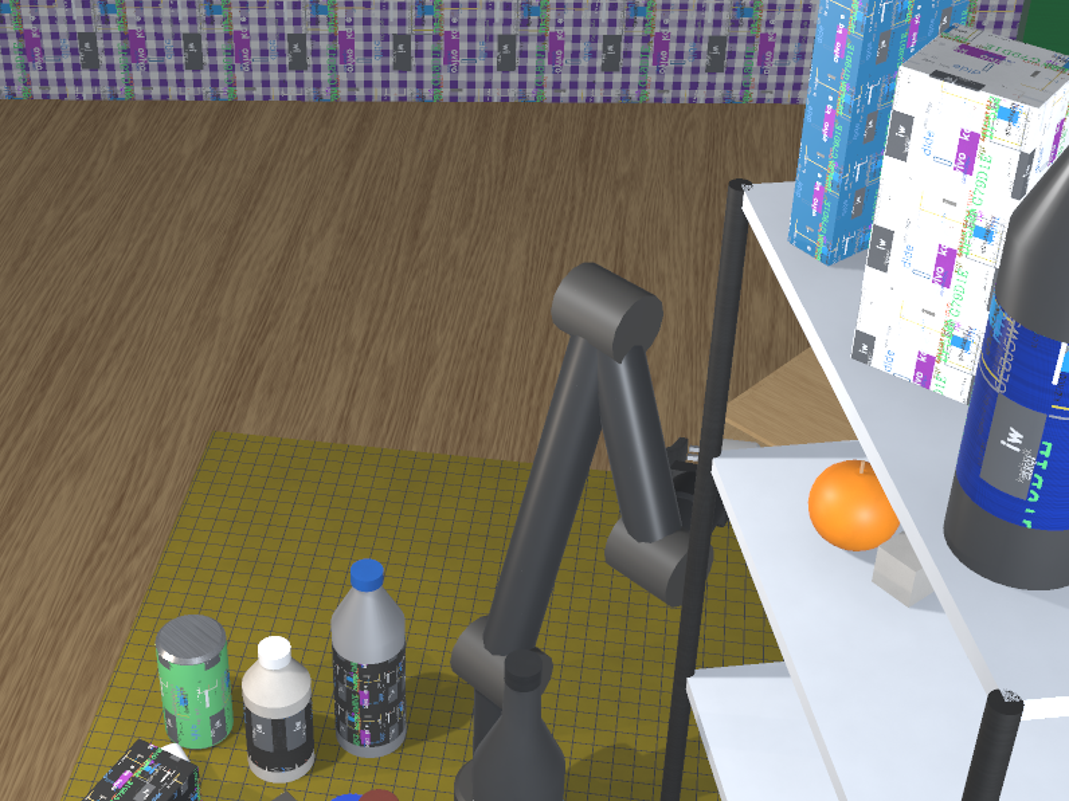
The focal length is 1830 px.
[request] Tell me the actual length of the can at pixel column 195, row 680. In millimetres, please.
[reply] 132
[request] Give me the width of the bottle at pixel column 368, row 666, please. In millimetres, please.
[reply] 67
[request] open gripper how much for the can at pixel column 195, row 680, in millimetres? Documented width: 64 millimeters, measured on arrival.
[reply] 64
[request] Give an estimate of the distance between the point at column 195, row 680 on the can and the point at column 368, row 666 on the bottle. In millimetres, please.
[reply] 165
